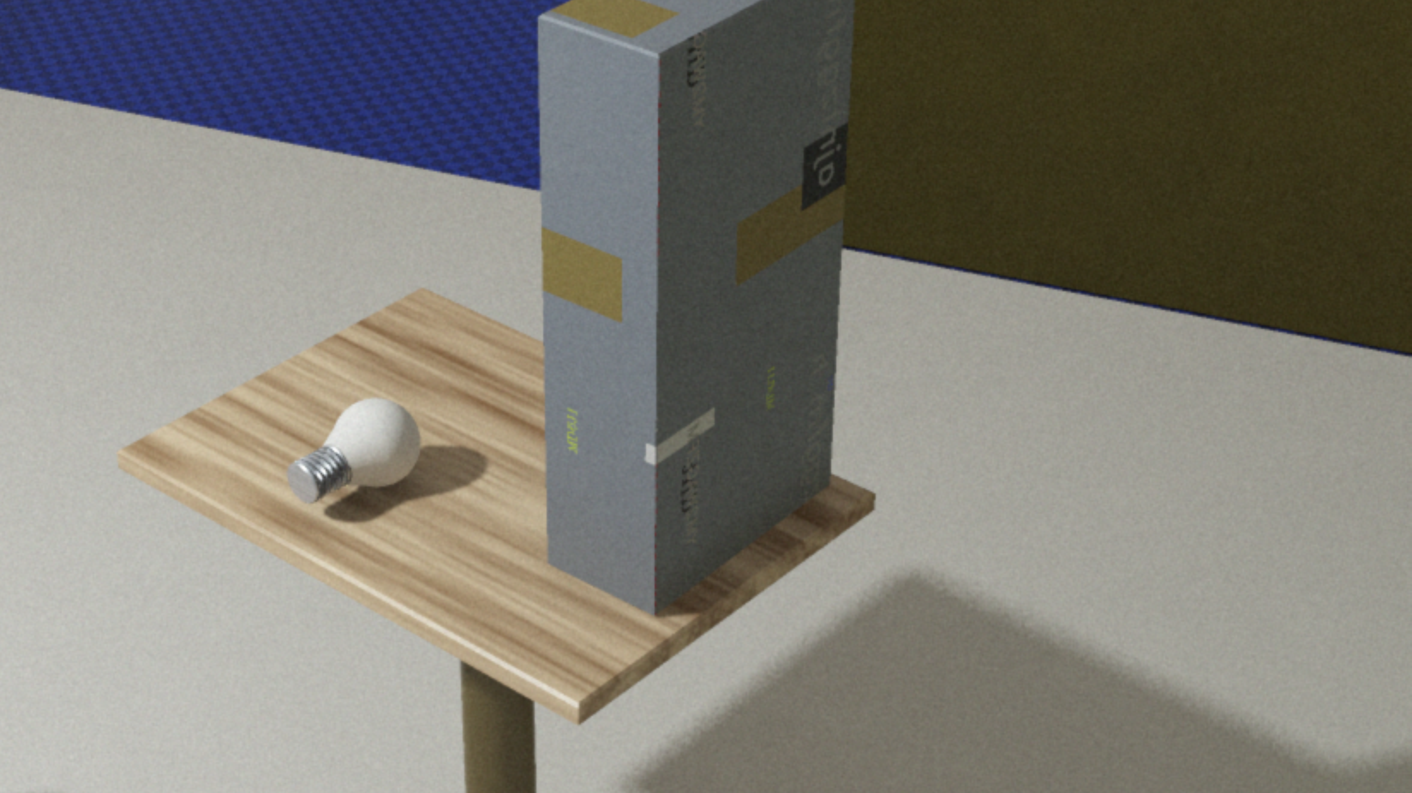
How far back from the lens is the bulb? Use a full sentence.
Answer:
The camera is separated from the bulb by 786 mm.
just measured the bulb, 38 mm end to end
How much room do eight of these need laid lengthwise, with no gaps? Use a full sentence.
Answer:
That comes to 304 mm.
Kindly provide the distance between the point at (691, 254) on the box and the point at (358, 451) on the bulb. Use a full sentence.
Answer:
The 3D distance between the point at (691, 254) on the box and the point at (358, 451) on the bulb comes to 137 mm.
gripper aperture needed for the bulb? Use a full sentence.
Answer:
The width across the bulb works out to 21 mm.
